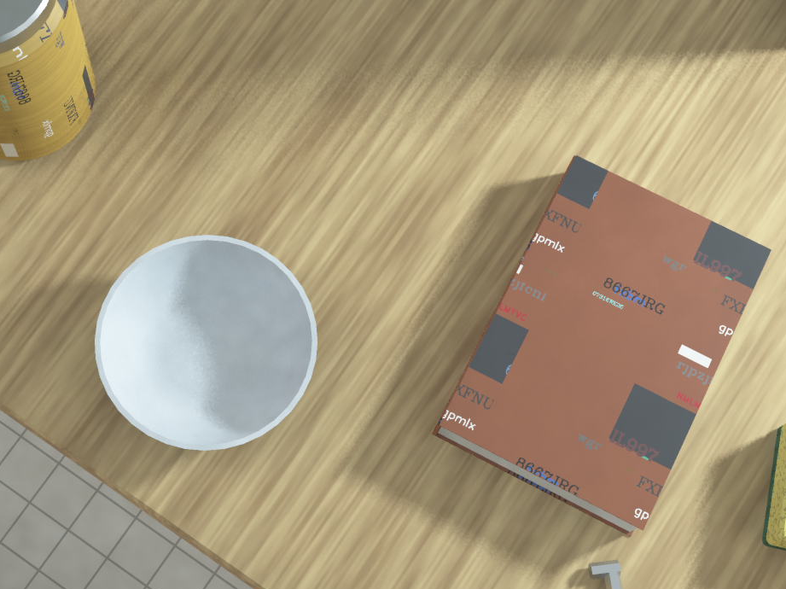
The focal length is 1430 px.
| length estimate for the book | 18 cm. |
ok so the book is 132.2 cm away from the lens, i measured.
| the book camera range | 132.2 cm. |
